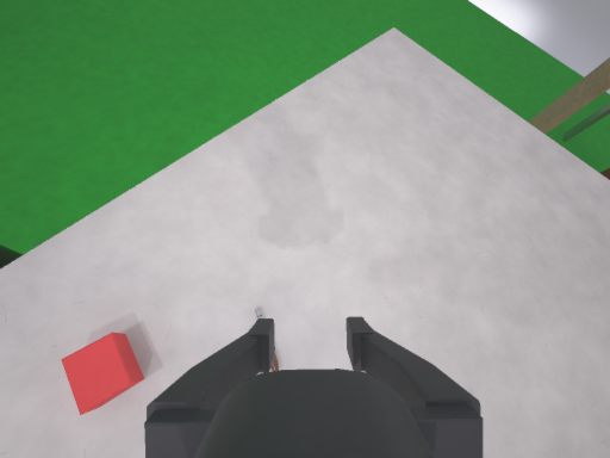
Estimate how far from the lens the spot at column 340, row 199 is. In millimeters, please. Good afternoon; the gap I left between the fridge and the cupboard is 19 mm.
409 mm
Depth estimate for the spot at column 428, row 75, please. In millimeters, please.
610 mm
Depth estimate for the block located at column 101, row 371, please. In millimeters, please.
232 mm
